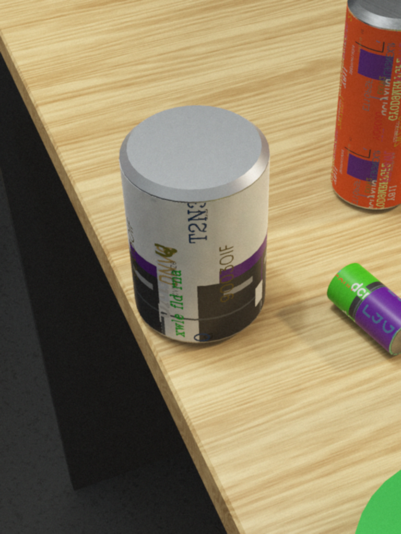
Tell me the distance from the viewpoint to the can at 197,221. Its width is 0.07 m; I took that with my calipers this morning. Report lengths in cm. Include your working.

True size ≈ 7.0 cm, as given
Opposite edges: (126, 224), (267, 224)
Size in pixels = 267 - 126 = 141 px
Focal length ≈ 950 px
Depth = focal length · true size / size in pixels = 950 · 7.0 / 141 = 47.2 cm
